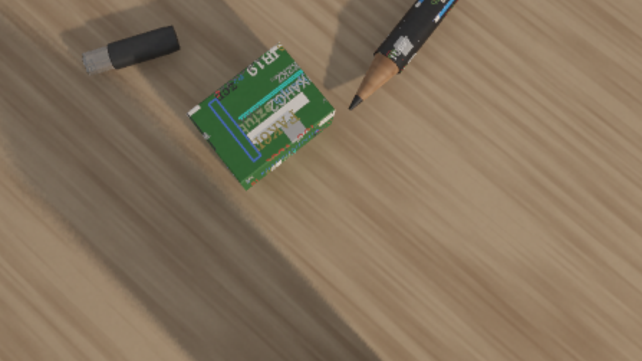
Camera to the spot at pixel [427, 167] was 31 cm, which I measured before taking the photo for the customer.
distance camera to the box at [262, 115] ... 28 cm
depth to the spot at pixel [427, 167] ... 31 cm
